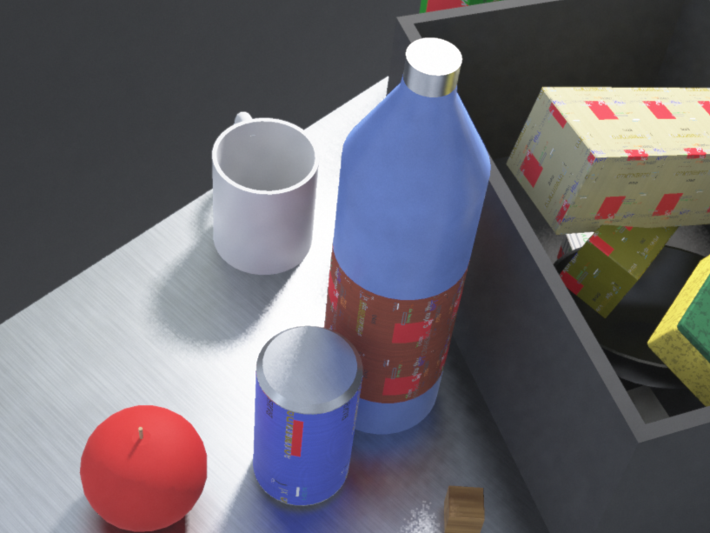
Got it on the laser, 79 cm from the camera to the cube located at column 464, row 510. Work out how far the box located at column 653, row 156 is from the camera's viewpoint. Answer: 77.3 cm from the camera.
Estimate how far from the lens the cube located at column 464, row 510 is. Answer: That's given as 79 cm.
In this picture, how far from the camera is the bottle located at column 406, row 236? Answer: 68.7 cm from the camera.
